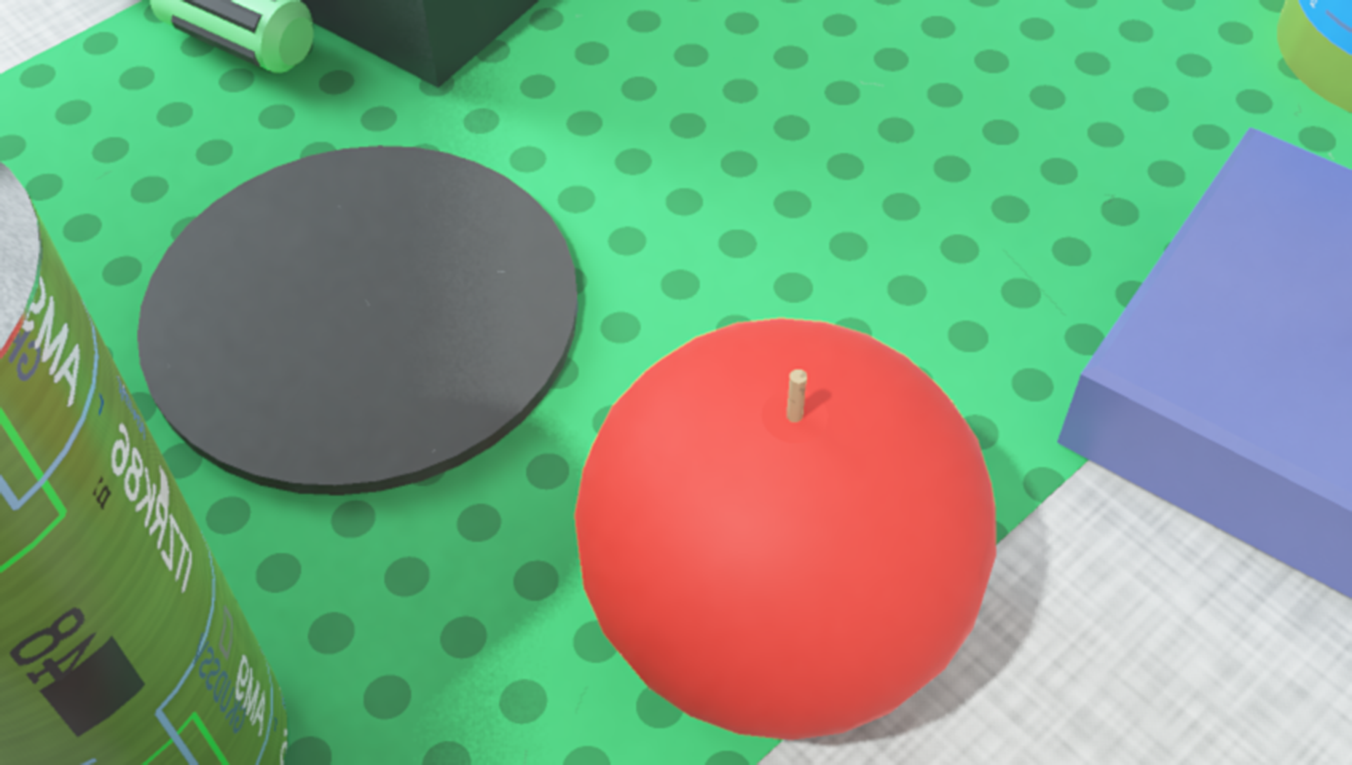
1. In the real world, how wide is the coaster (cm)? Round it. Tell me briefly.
Roughly 9 cm.
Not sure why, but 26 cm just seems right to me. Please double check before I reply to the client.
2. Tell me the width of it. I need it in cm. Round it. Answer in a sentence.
My estimate is 9 cm.
